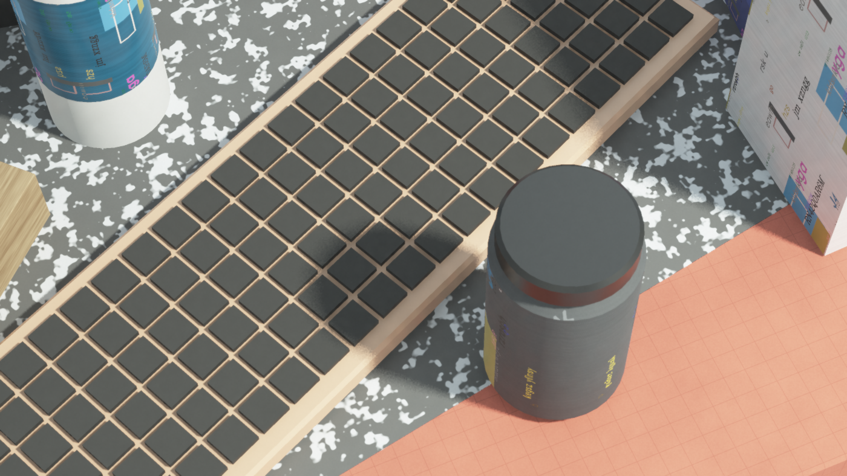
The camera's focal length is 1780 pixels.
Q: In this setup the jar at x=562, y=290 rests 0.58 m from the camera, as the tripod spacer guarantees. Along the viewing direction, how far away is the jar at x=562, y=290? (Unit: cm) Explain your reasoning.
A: Distance from the camera ≈ 58.0 cm (from the question)
There's nothing to calculate: the depth is 58.0 cm.
